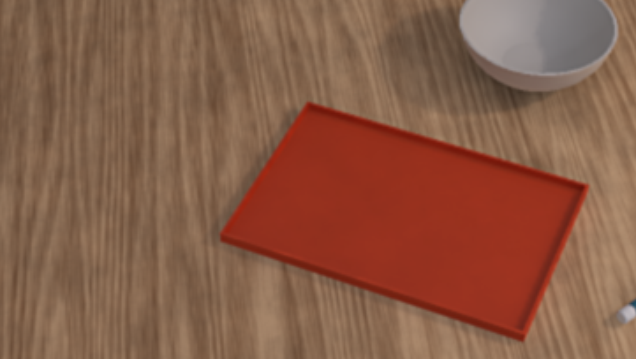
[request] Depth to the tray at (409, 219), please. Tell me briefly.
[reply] Its depth is about 1.35 m.
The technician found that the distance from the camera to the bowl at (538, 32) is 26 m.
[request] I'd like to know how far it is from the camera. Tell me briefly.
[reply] Roughly 1.54 m. The 26 m figure must have the wrong number or unit.
